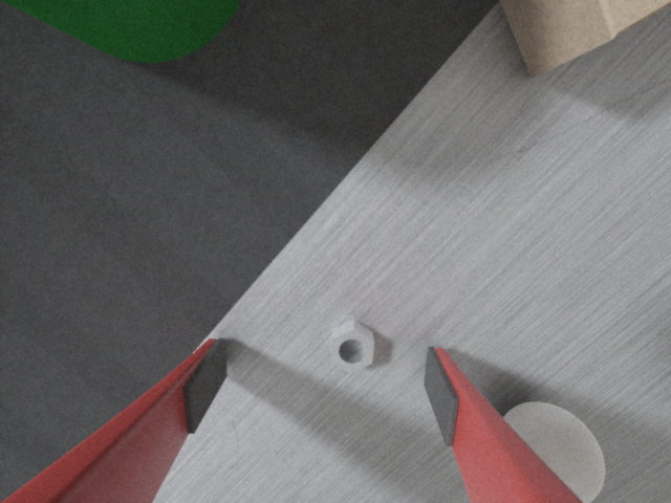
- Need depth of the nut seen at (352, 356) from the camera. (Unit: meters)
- About 0.128 metres.
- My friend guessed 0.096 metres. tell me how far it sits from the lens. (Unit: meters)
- Looks like 0.128 metres.
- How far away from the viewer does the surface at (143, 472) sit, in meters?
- Somewhere near 0.081 metres.
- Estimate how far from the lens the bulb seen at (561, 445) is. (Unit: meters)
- It's roughly 0.109 metres from the lens.
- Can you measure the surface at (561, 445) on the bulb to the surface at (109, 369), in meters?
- I get 0.174 metres.
